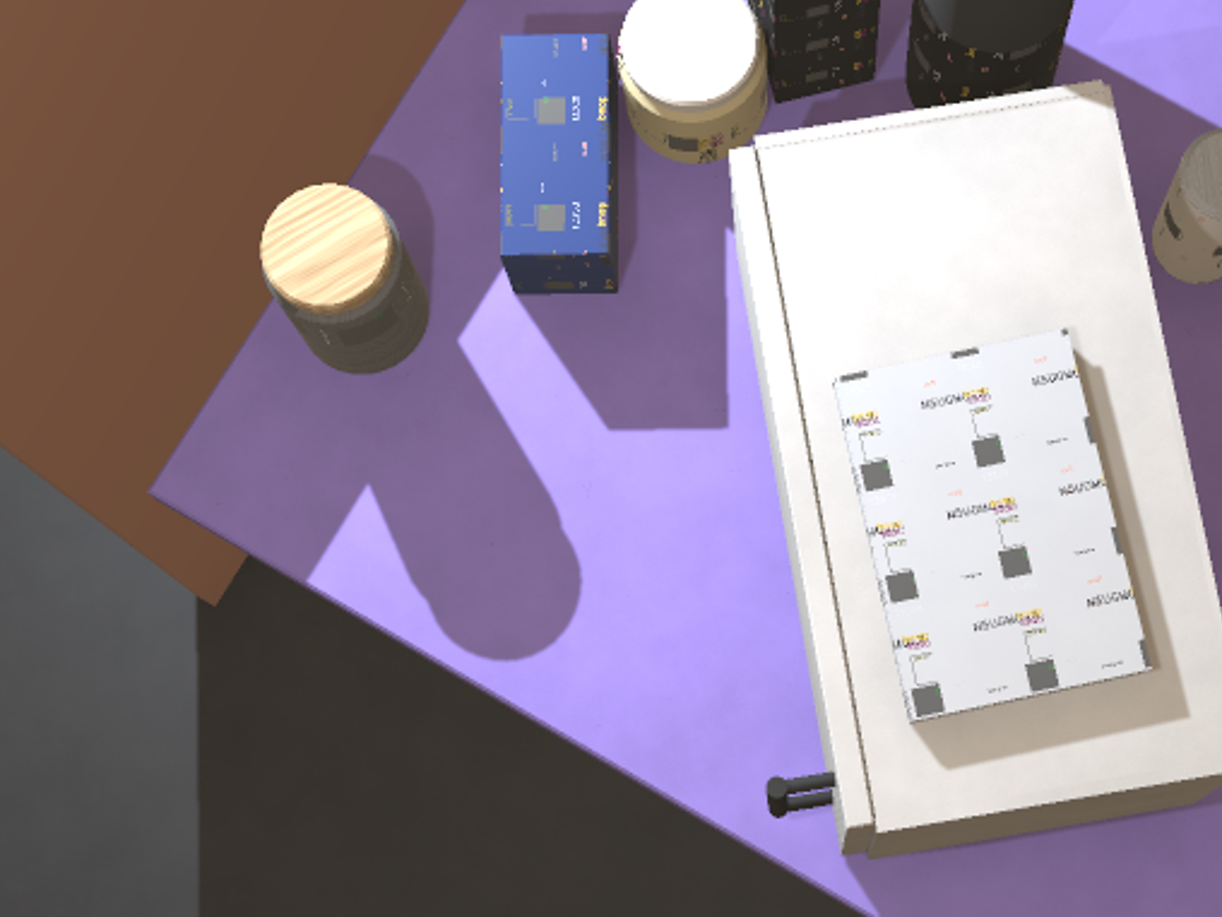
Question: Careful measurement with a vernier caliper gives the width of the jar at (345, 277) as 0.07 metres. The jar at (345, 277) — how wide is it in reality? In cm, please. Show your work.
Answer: Actual size ≈ 7.0 cm (given)
No estimate is needed, so the answer is 7.0 cm.
